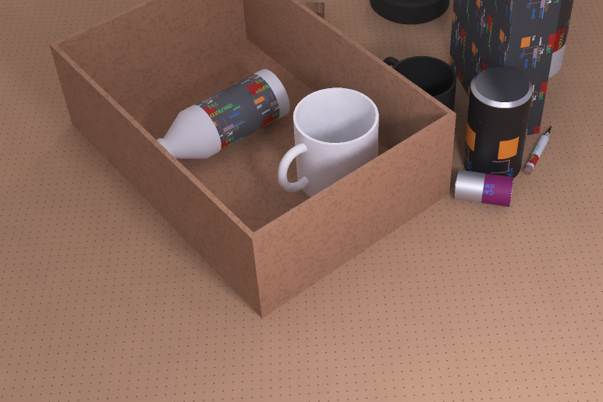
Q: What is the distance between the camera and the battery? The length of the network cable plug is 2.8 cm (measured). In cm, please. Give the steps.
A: True size ~ 6.1 cm
Edge pixels: (455, 184), (511, 192)
Size in the image = sqrt((511 - 455)**2 + (192 - 184)**2) = 57 px
Focal length ~ 980 px
Distance = focal length * true size / size in the image = 980 * 6.1 / 57 = 104.9 cm
